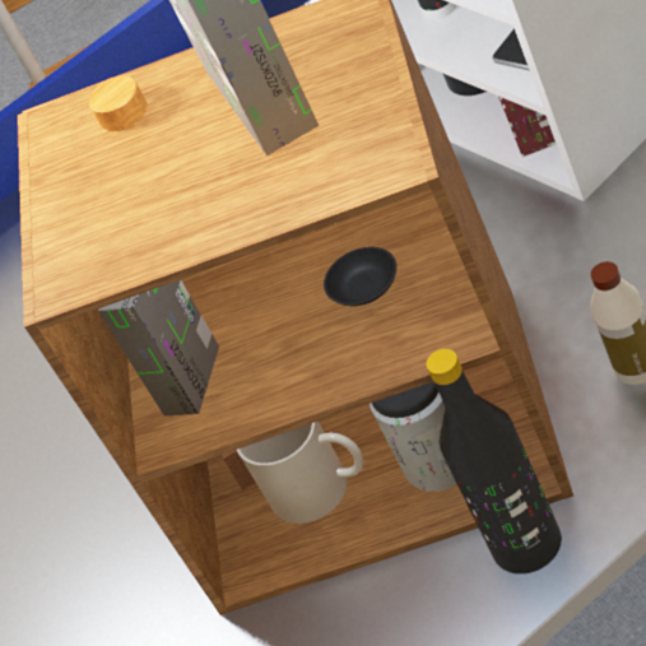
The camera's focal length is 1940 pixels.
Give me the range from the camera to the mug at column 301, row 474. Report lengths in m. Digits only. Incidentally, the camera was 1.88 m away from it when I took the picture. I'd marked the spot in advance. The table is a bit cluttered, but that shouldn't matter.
1.88
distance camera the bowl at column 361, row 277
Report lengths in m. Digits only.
1.81
